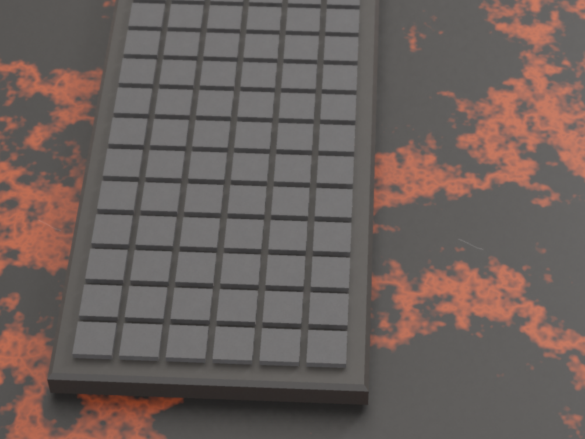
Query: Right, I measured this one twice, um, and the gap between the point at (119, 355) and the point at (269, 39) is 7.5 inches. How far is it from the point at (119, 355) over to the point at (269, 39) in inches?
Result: The Euclidean distance from the point at (119, 355) to the point at (269, 39) measures 7.5 inches.
